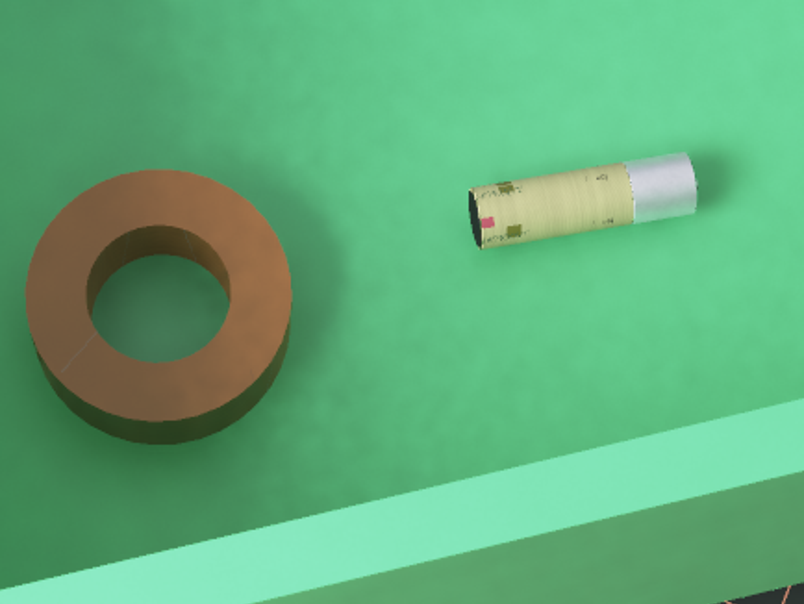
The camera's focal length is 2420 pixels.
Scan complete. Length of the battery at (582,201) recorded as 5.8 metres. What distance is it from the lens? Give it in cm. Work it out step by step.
5.8 metres can't be right, so I'll go by the picture.
Actual span ≈ 5.1 cm
Opposite edges: (470, 219), (695, 181)
Span in the image = √((695 - 470)² + (219 - 181)²) = 228 px
Depth = focal length · actual span / span in the image = 2420 · 5.1 / 228 = 54.1 cm
